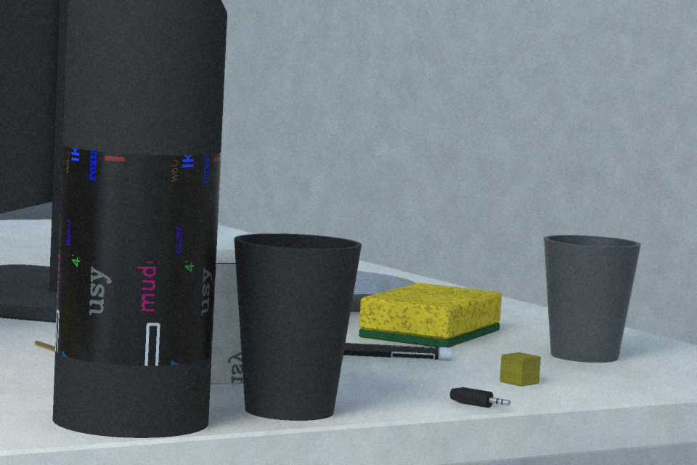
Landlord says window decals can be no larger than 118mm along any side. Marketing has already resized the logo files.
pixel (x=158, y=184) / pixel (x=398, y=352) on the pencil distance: 351mm
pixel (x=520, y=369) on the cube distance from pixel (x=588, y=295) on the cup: 120mm
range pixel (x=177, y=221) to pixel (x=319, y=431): 153mm
